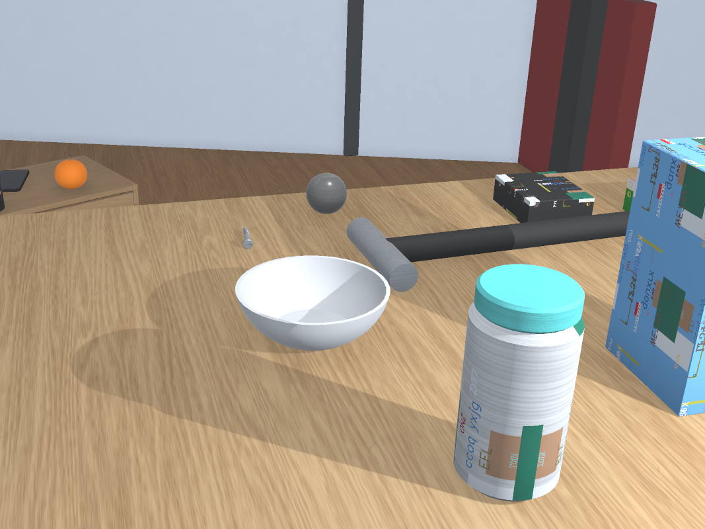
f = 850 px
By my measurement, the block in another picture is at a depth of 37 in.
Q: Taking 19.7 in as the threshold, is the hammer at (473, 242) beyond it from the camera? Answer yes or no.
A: yes
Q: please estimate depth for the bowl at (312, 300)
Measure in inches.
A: 27.1
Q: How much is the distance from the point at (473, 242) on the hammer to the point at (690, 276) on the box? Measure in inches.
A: 10.3
